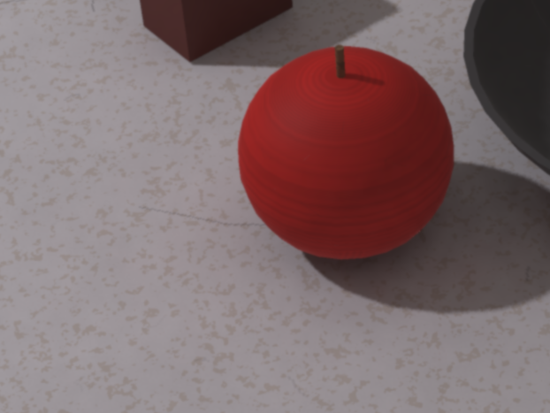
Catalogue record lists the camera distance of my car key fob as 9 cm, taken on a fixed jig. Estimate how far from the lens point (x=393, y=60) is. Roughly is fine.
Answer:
Maybe 52 cm.
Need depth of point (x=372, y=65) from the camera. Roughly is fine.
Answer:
I'd estimate 52 cm.
